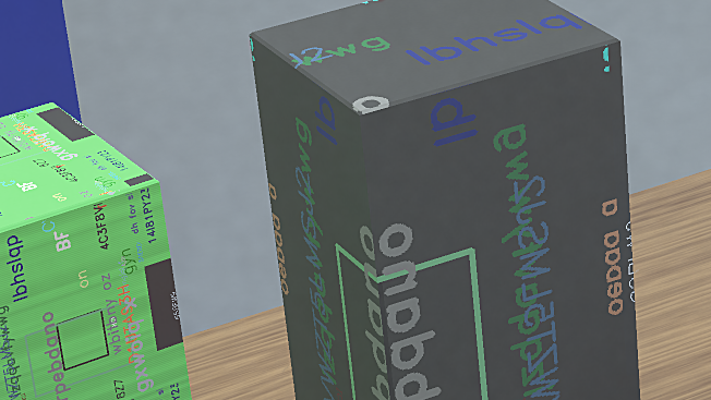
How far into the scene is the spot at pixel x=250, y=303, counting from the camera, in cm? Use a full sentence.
The camera sees the spot at pixel x=250, y=303 at a depth of 240.8 cm.
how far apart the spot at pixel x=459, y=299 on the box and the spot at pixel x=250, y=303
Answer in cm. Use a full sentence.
The straight-line distance between the spot at pixel x=459, y=299 on the box and the spot at pixel x=250, y=303 is 177.1 cm.
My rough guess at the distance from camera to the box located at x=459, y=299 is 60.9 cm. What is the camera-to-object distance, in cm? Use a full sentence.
The camera is separated from the box located at x=459, y=299 by 64.4 cm.
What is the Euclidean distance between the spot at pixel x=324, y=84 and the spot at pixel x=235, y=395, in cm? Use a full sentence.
The straight-line distance between the spot at pixel x=324, y=84 and the spot at pixel x=235, y=395 is 25.6 cm.
